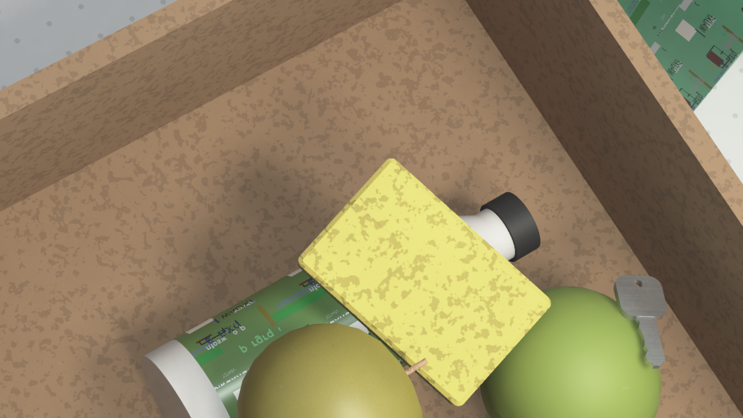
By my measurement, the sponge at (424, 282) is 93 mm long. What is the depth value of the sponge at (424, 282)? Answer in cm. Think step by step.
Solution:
Physical size = 9.3 cm (your figure)
Endpoints: (342, 209), (505, 356)
Size in the image = √((505 - 342)² + (356 - 209)²) = 219 px
Focal length ≈ 2150 px
Distance from the camera = focal length · physical size / size in the image = 2150 · 9.3 / 219 = 91.3 cm
